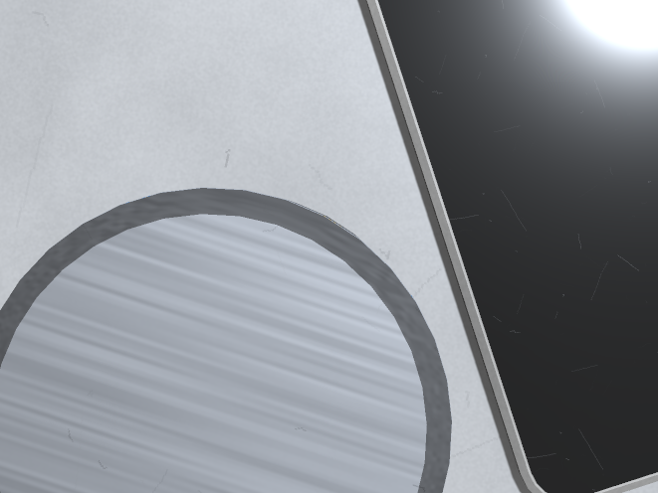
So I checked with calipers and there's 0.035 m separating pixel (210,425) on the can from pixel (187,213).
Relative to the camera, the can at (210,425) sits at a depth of 0.344 m.
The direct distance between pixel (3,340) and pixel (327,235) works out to 0.056 m.
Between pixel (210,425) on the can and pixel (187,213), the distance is 0.035 m.
